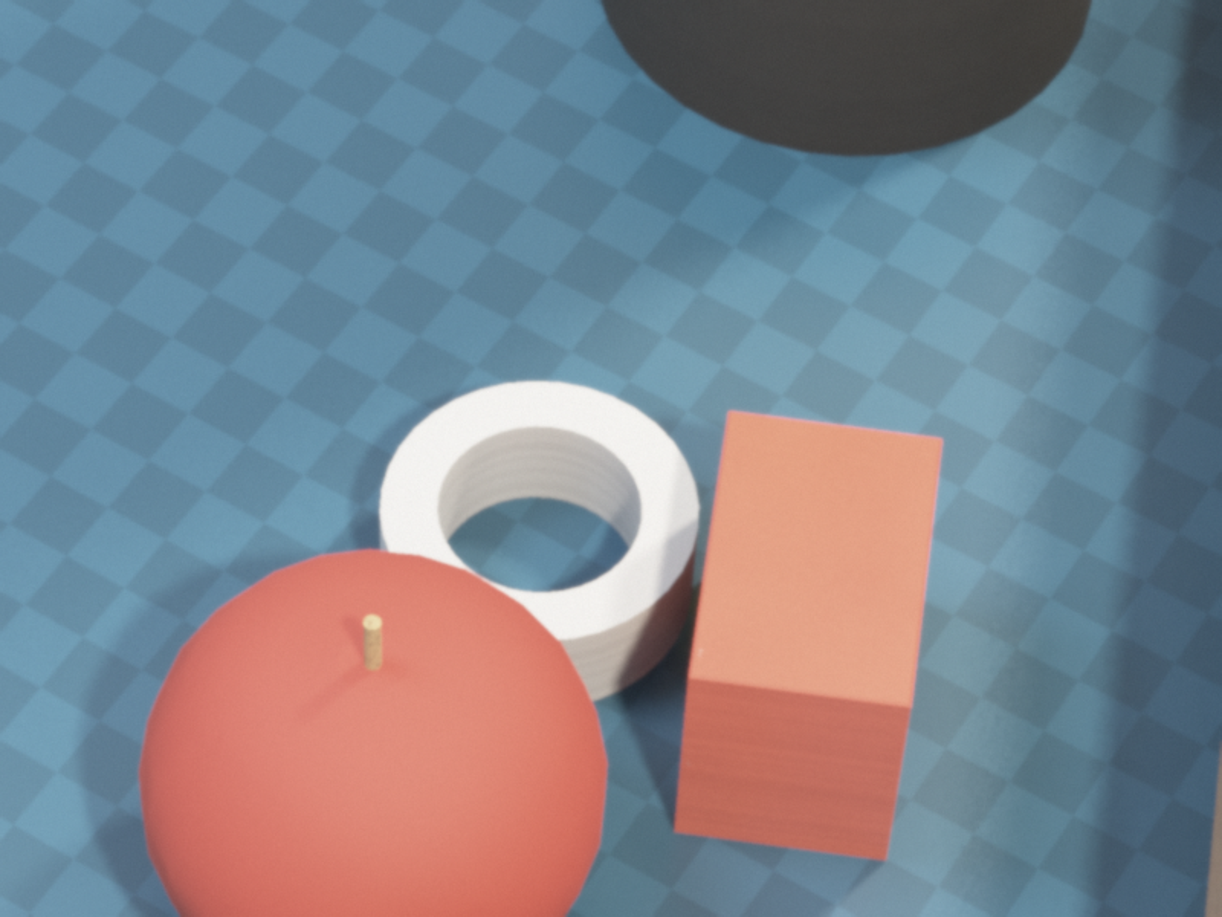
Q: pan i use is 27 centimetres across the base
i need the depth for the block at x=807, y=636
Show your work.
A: Physical size ≈ 6.5 cm
Edge pixels: (779, 846), (834, 425)
Apparent size = sqrt((834 - 779)^2 + (846 - 425)^2) = 425 px
Focal length ≈ 4660 px
Depth = focal length * physical size / apparent size = 4660 * 6.5 / 425 = 71.3 cm
